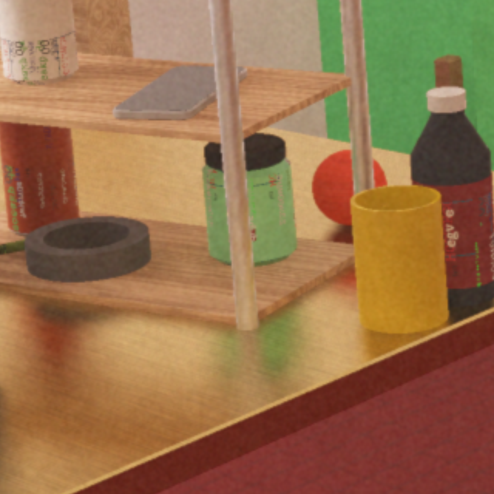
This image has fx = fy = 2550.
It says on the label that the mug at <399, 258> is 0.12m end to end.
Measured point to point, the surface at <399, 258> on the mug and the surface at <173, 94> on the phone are 0.25m apart.
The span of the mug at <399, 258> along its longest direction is 0.12m.
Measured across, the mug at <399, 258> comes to 0.07m.
